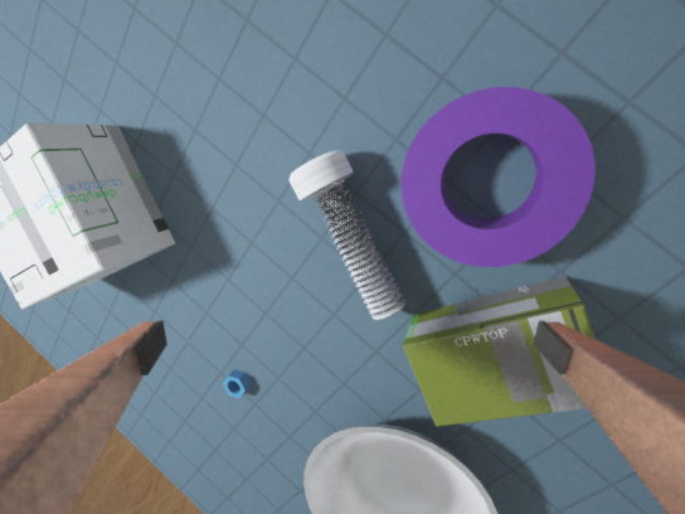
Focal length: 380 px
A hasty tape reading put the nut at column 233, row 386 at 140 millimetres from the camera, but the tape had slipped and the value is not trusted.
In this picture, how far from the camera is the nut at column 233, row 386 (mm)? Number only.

218

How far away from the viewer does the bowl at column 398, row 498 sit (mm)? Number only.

201

